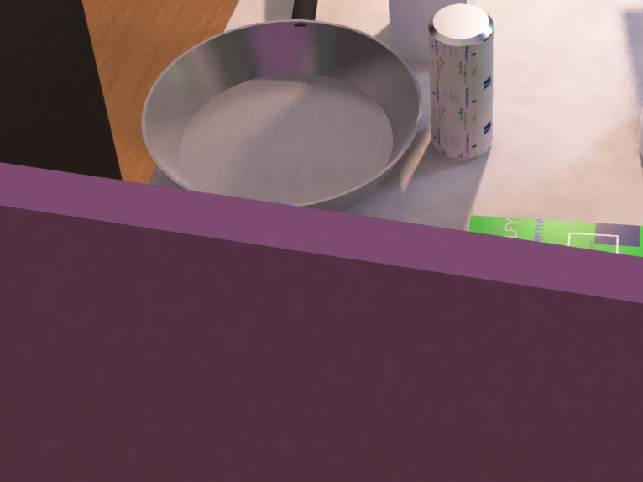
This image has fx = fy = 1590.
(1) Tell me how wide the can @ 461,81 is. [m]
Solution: Just about 0.05 meters.
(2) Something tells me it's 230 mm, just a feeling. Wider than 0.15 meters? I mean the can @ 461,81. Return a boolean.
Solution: False
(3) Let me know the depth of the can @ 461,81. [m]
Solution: The can @ 461,81 sits about 1.3 meters away.
